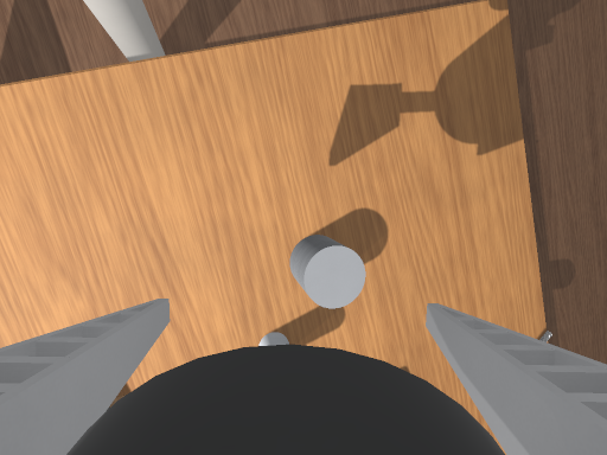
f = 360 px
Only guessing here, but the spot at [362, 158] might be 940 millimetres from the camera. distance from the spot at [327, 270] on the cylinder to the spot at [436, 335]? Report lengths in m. About 0.124 metres apart.
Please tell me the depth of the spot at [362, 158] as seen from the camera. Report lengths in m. Around 0.291 metres.
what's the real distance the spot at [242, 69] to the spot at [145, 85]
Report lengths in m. Roughly 0.068 metres.
